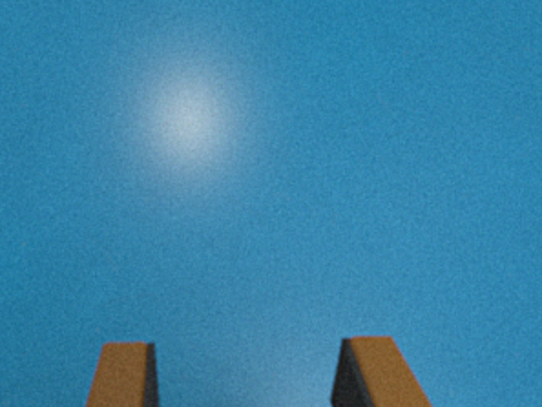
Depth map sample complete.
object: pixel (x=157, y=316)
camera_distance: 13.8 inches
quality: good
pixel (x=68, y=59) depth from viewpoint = 16.6 inches.
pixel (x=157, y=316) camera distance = 13.8 inches.
